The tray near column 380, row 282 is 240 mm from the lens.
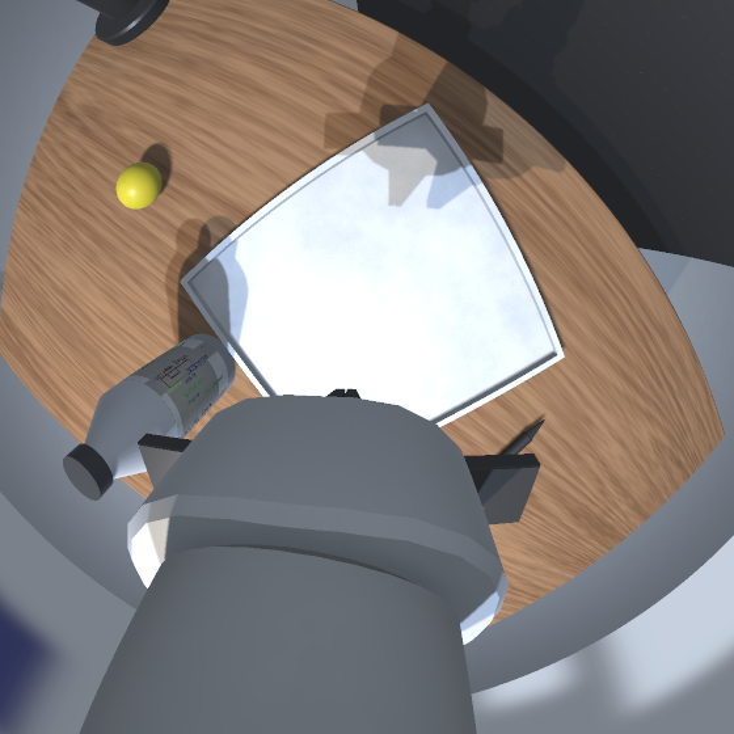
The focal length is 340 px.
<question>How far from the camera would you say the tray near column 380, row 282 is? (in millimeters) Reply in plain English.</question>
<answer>The z-distance from the camera to the tray near column 380, row 282 is 240 mm.</answer>
